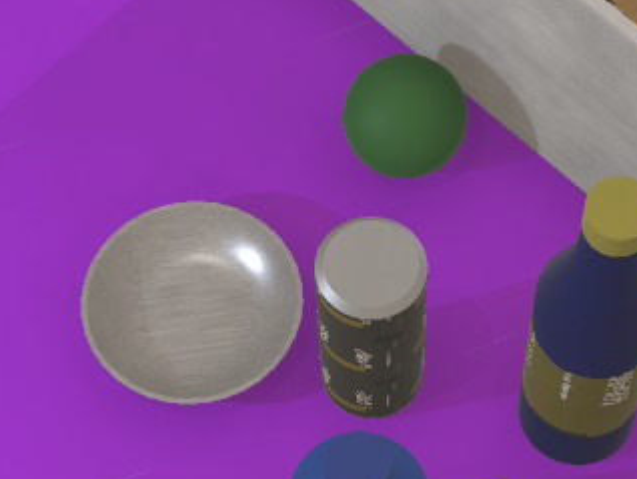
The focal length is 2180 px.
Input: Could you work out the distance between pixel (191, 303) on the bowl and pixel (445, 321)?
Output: 5.3 in
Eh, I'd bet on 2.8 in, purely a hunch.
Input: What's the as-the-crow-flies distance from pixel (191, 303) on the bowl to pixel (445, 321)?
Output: 5.3 in
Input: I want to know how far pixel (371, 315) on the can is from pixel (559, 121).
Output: 7.7 in
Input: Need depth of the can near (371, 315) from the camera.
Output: 39.7 in
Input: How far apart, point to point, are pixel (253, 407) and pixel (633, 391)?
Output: 8.1 in
